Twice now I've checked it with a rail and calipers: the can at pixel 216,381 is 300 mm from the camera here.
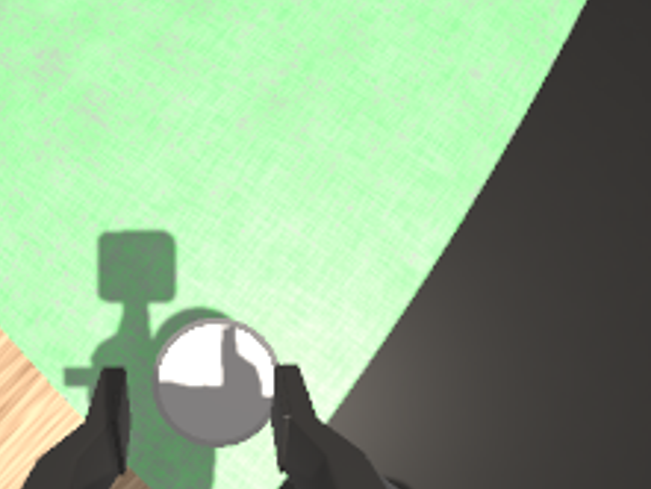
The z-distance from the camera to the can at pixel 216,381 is 300 mm.
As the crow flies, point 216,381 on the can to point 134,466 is 151 mm.
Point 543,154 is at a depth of 1503 mm.
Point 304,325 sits 433 mm from the camera.
